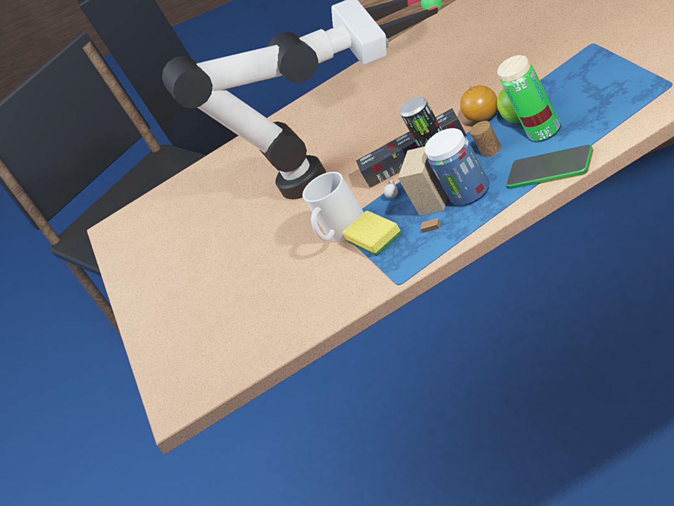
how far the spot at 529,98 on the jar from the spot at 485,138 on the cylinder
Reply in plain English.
roughly 0.4 feet
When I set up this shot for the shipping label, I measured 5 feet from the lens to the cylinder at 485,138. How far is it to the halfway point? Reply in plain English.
That would be 2.5 feet.
